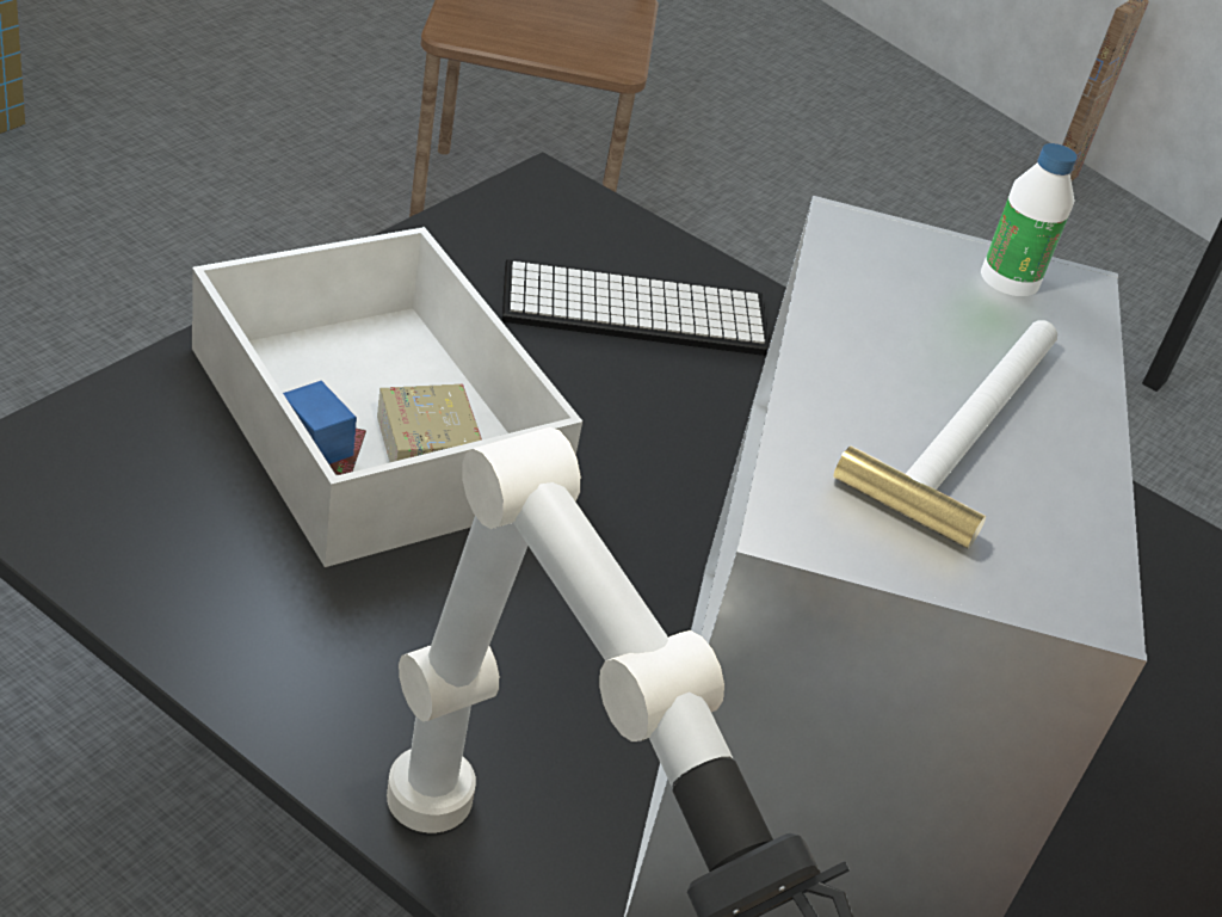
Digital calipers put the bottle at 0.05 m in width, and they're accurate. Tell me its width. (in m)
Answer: 0.05
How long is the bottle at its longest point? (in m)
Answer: 0.13
